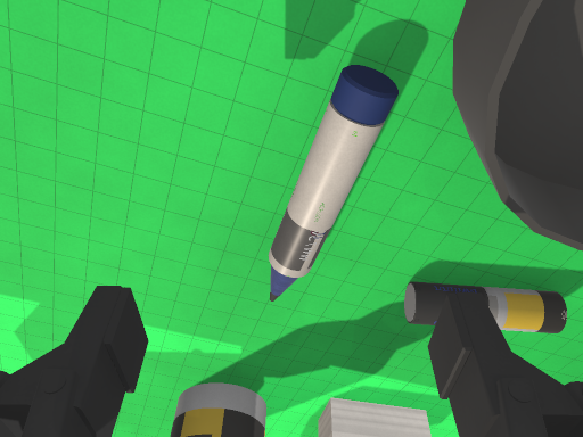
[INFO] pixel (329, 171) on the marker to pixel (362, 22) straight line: 4.5 centimeters
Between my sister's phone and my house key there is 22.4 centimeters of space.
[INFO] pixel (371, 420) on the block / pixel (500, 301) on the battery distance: 12 centimeters
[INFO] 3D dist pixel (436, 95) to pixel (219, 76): 7 centimeters
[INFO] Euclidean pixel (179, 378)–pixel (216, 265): 10.1 centimeters
